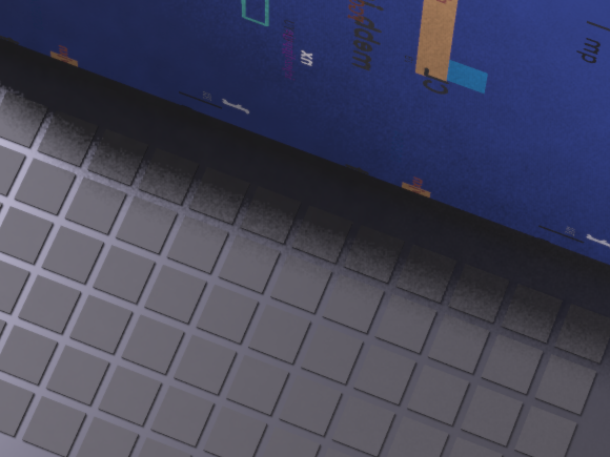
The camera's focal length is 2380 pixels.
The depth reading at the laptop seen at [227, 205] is 813 mm.
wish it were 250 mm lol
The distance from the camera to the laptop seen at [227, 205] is 813 mm.
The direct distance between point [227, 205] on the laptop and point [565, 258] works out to 116 mm.
